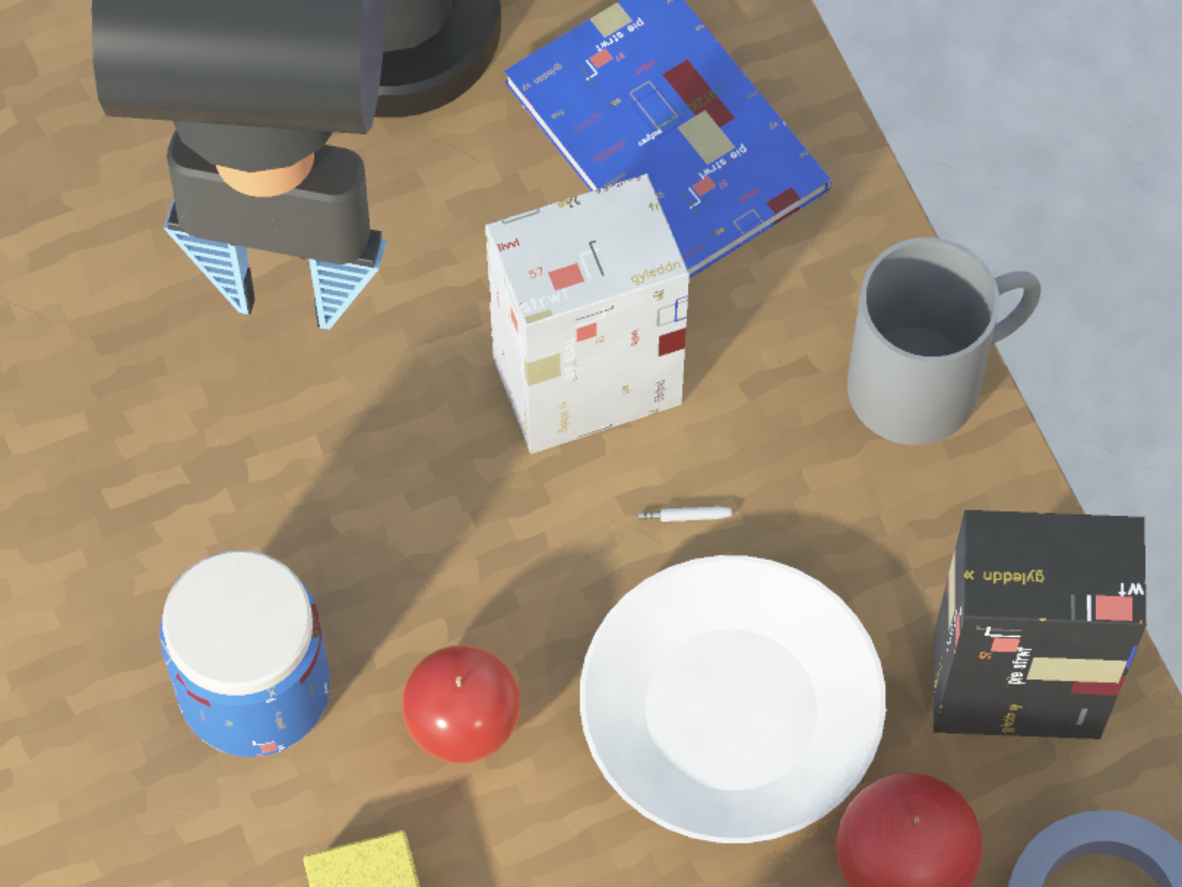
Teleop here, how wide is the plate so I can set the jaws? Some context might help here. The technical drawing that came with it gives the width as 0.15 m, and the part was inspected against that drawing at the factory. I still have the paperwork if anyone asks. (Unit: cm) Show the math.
Real size ≈ 15.0 cm (as stated)
Answer: 15.0 cm
